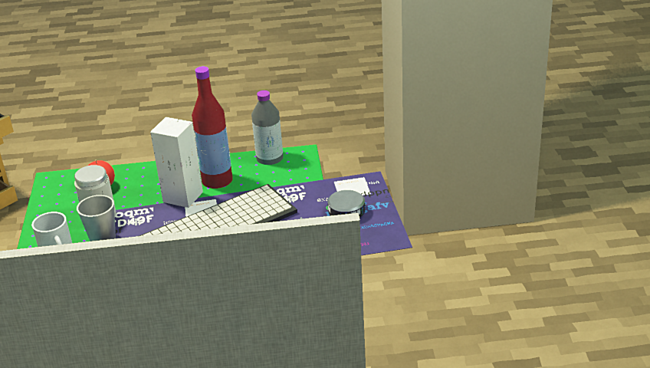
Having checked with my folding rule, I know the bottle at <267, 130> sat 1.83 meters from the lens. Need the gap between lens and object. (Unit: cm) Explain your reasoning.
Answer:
Depth ≈ 183.0 cm (as stated)
No estimate is needed, so the answer is 183.0 cm.
